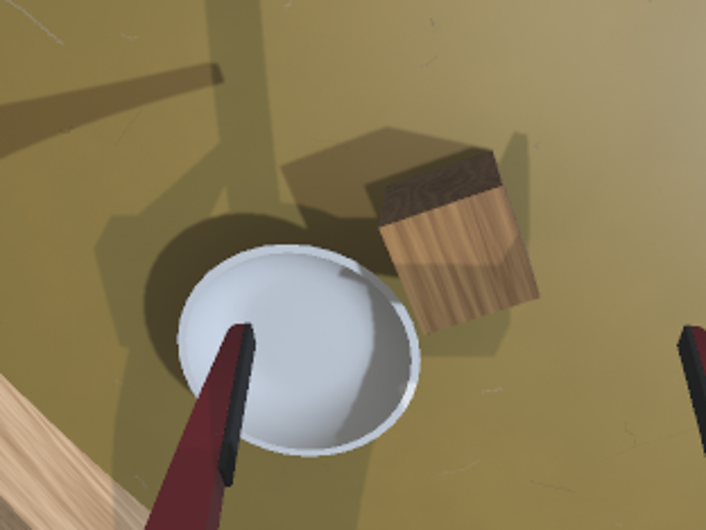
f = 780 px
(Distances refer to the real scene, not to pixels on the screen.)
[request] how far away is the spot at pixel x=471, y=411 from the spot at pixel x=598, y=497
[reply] 73 mm
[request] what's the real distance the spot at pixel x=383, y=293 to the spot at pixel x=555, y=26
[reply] 104 mm
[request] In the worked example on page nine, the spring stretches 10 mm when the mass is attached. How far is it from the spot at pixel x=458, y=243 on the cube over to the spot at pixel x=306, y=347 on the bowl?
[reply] 84 mm
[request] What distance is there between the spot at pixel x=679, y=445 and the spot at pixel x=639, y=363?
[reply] 47 mm
